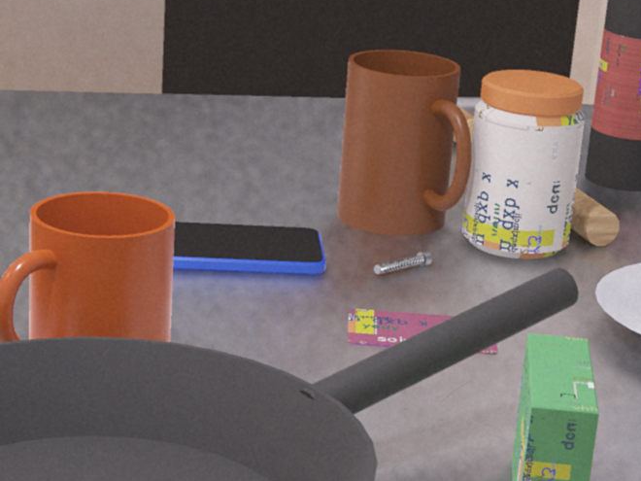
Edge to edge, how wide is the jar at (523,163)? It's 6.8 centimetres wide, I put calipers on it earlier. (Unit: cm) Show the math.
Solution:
Physical size ≈ 6.8 cm (from the question)
So the width is 6.8 cm.
